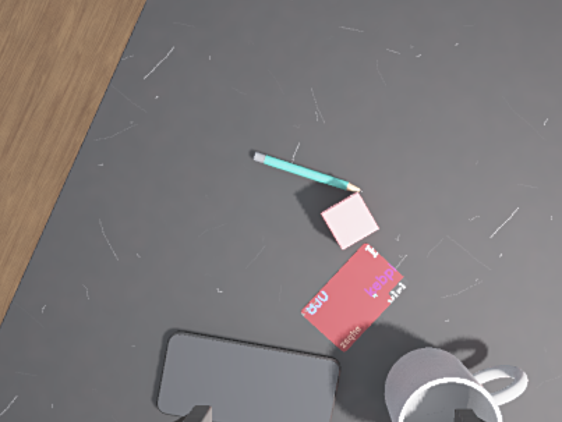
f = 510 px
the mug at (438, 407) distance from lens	44.2 cm.
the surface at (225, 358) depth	45.2 cm.
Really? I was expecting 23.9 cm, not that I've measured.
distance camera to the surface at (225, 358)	45.2 cm.
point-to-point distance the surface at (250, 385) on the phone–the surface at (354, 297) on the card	11.9 cm.
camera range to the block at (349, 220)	41.6 cm.
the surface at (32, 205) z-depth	132 cm.
